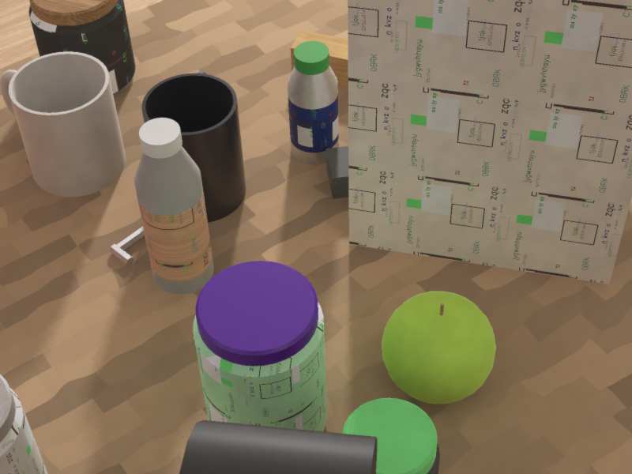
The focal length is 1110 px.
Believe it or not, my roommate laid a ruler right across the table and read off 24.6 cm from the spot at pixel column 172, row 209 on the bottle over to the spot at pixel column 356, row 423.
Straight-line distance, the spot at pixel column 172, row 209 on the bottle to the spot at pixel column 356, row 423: 24.6 cm.
